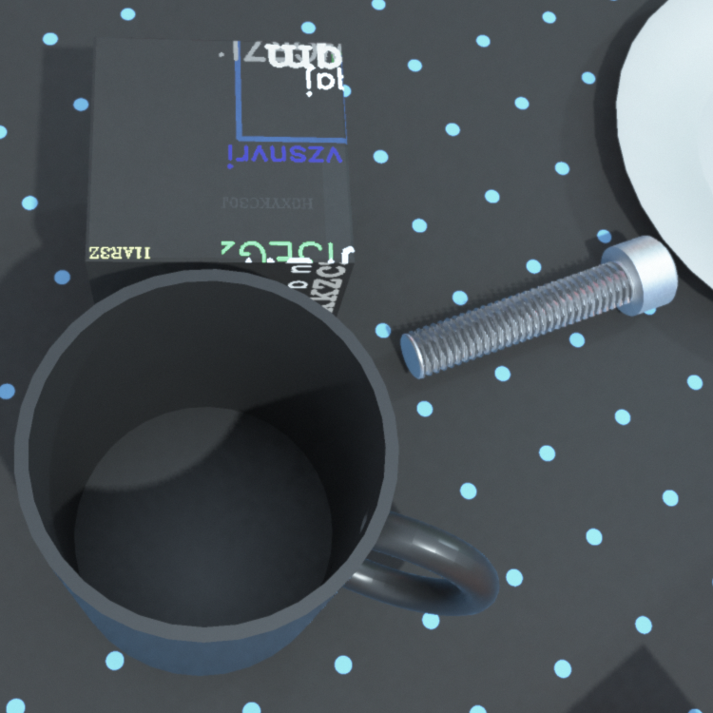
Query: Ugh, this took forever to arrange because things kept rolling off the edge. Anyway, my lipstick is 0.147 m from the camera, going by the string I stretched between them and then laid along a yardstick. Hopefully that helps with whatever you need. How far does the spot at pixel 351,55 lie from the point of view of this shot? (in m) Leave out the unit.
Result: 0.402
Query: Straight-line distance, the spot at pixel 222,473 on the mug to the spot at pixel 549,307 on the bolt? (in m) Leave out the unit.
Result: 0.119
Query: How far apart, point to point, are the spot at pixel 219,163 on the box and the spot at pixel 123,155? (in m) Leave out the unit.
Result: 0.025
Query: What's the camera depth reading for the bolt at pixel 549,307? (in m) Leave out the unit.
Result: 0.357
